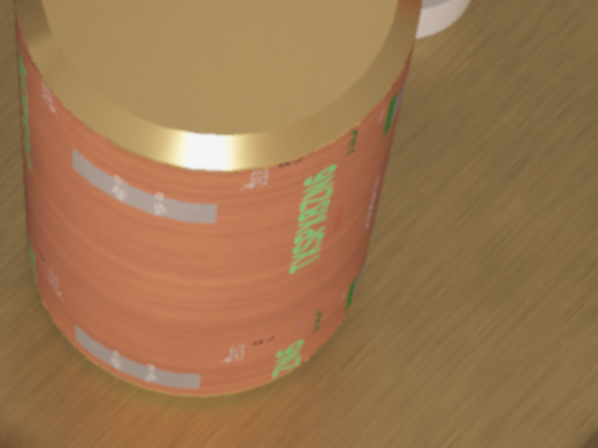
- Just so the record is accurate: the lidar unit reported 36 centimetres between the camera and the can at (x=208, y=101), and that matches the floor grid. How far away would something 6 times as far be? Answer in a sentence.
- That would be 216 centimetres.
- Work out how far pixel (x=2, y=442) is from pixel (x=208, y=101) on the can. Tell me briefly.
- 9.3 centimetres
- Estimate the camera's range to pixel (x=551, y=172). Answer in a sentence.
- It's 45.6 centimetres away.
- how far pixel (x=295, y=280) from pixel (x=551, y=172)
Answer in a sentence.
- I get 6.6 centimetres.
